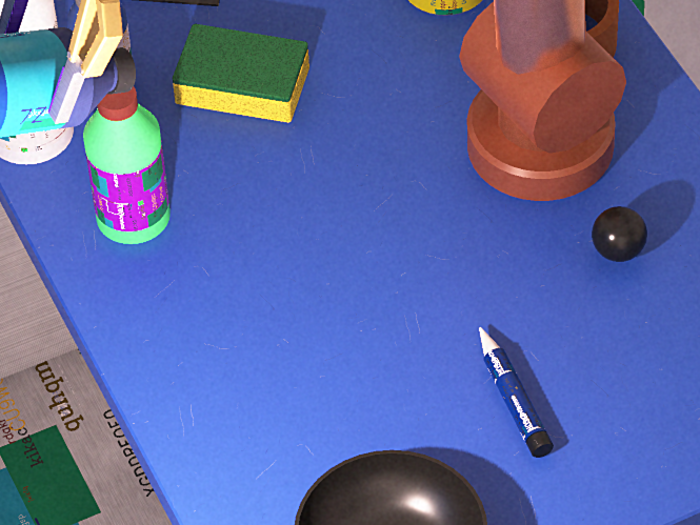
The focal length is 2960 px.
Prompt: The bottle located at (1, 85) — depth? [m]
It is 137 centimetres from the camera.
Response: 1.37 meters

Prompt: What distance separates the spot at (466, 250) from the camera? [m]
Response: 1.67 meters

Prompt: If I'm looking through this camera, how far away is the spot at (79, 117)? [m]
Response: 1.41 meters

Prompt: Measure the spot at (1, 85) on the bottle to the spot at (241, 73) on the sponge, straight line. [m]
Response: 0.37 meters

